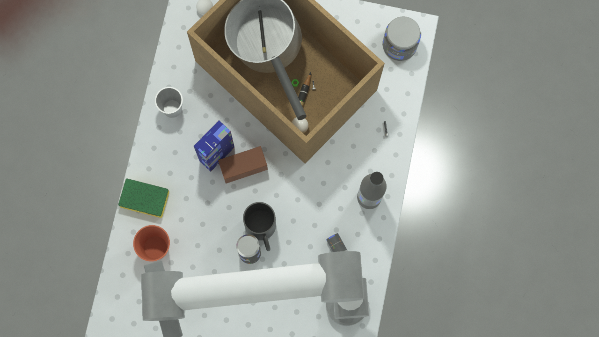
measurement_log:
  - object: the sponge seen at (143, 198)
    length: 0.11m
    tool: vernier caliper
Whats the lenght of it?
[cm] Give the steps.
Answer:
Physical span ≈ 11.0 cm, as given
There's nothing to calculate: the length is 11.0 cm.
